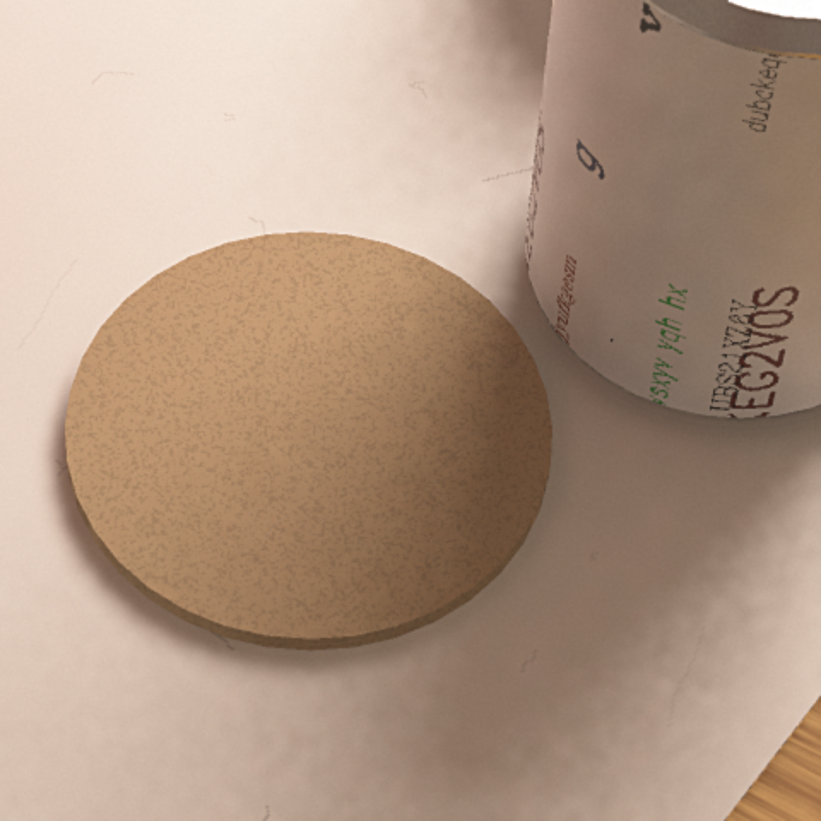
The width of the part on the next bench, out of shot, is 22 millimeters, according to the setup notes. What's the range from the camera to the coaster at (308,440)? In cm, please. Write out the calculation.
Physical span ≈ 8.7 cm
Edge pixels: (65, 440), (551, 440)
Apparent span = 551 − 65 = 486 px
Focal length ≈ 3420 px
Distance from the camera = focal length × physical span / apparent span = 3420 × 8.7 / 486 = 61.2 cm
